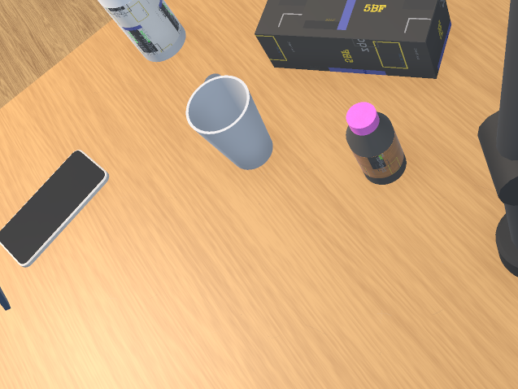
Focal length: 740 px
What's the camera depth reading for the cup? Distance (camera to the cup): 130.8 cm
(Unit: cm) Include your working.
Depth ≈ 130.8 cm (your figure)
No estimate is needed, so the answer is 130.8 cm.
